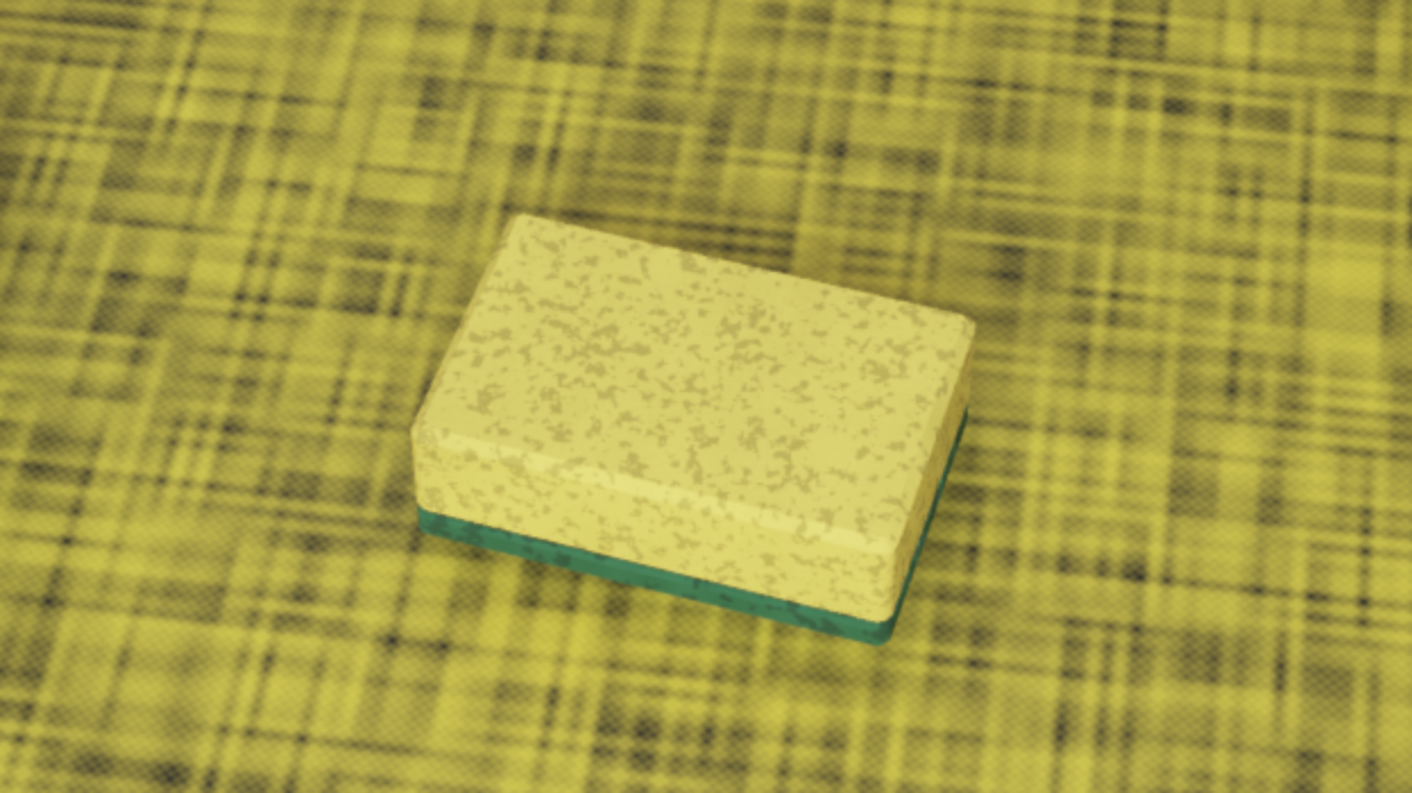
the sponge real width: 6.2 cm
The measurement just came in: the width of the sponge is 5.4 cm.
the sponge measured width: 5.4 cm
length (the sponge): 8 cm
